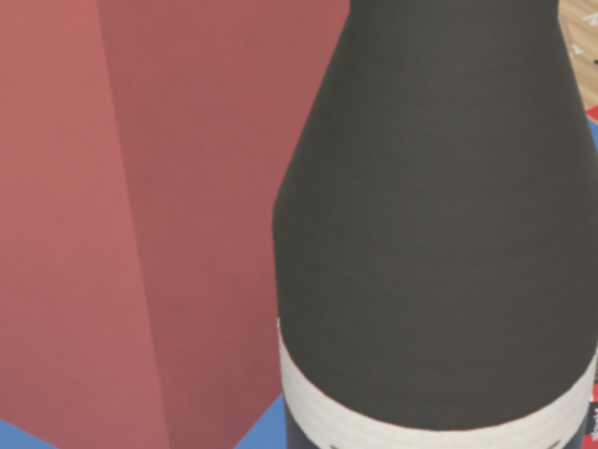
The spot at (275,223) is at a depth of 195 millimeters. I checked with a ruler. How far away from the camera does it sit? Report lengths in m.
0.195 m
